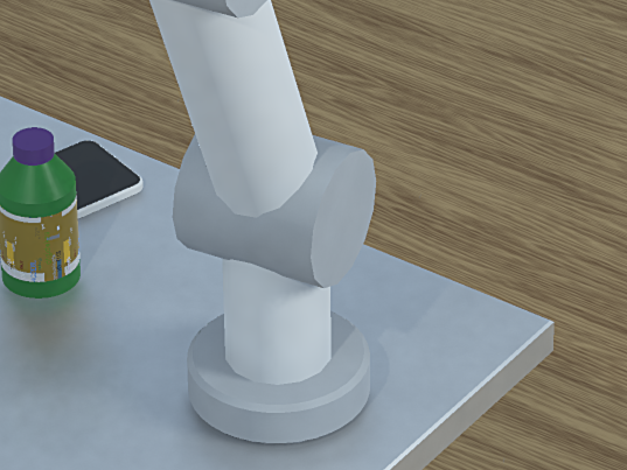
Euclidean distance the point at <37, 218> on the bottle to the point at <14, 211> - 0.02 metres
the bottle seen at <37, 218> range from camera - 3.21 metres
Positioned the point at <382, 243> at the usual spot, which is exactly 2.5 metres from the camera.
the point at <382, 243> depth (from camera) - 2.5 metres
